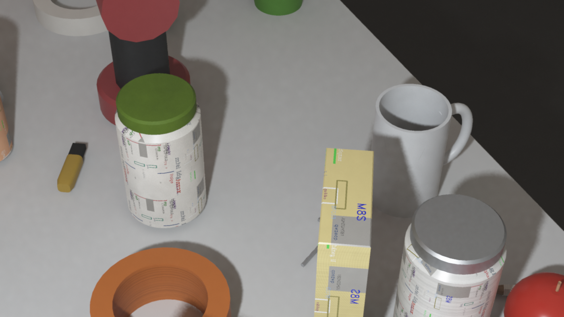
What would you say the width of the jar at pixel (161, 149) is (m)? I'd estimate 0.072 meters.
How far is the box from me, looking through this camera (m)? Around 0.62 meters.
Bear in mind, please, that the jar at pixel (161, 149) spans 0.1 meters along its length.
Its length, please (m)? 0.1 meters.
